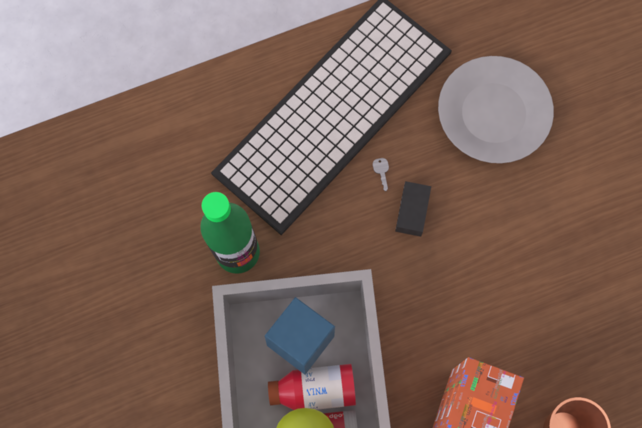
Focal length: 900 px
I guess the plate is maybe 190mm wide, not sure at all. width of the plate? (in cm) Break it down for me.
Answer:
Depth ≈ 124.0 cm
Edges: (438, 109), (553, 109)
Size in pixels = 553 − 438 = 115 px
Real size = depth × size in pixels ÷ focal length = 124.0 × 115 ÷ 900 = 15.8 cm
